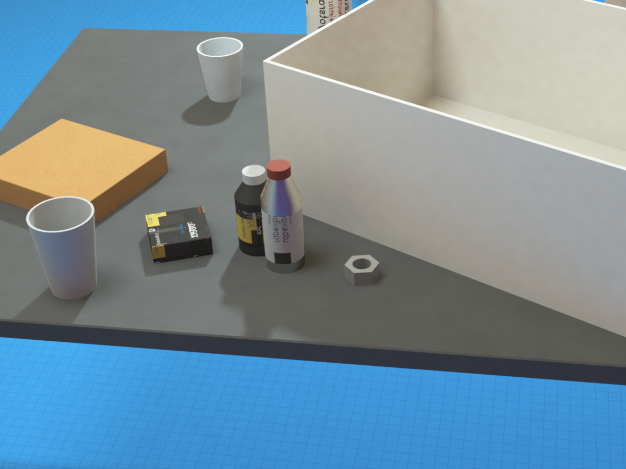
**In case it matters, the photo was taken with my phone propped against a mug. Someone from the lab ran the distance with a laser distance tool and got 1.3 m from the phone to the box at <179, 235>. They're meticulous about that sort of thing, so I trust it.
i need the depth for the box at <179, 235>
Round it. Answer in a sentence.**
The box at <179, 235> is at a depth of 1.3 m.

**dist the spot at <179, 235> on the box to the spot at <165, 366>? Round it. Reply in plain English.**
Straight-line distance, the spot at <179, 235> on the box to the spot at <165, 366>: 0.8 m.

